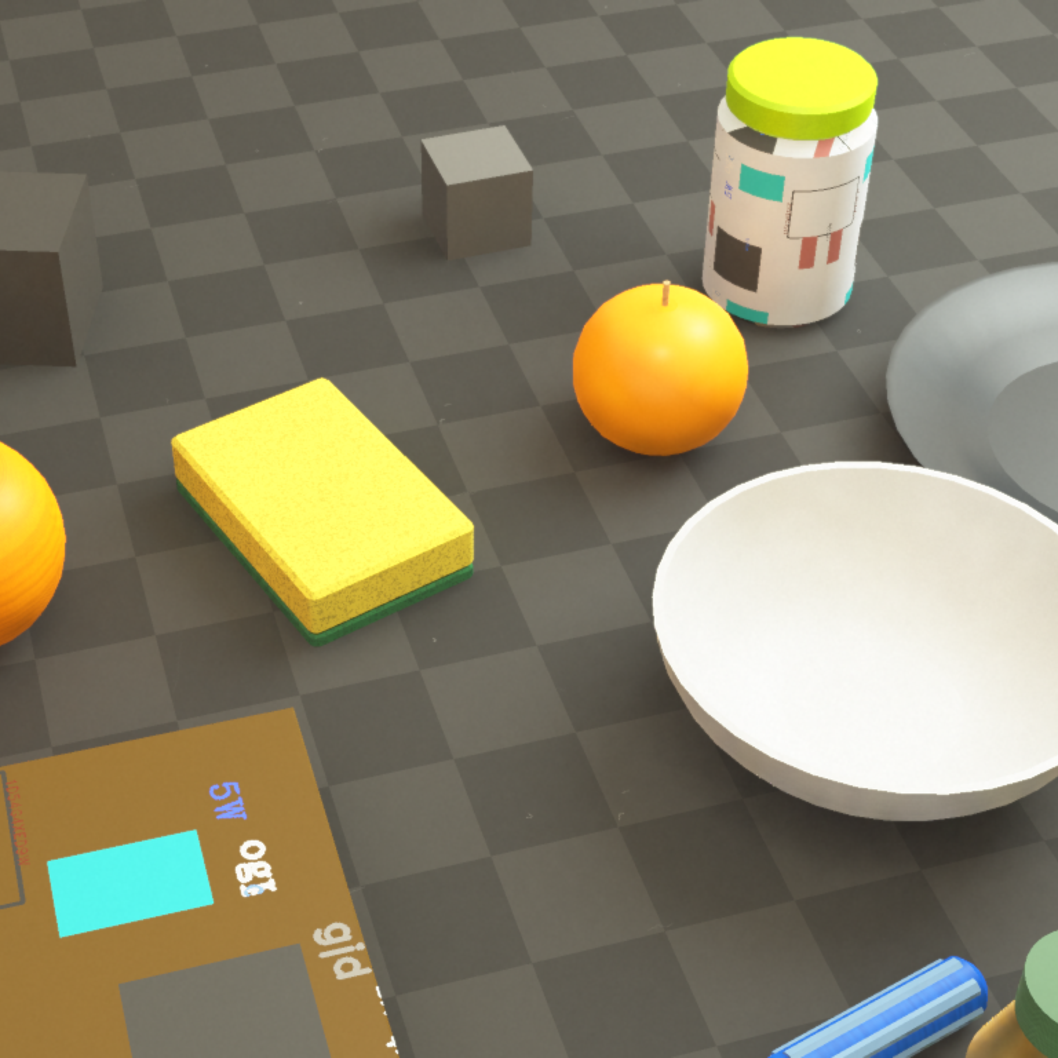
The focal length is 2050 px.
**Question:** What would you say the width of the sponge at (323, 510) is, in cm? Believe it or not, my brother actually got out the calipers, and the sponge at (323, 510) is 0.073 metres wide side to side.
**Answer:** 7.3 cm.

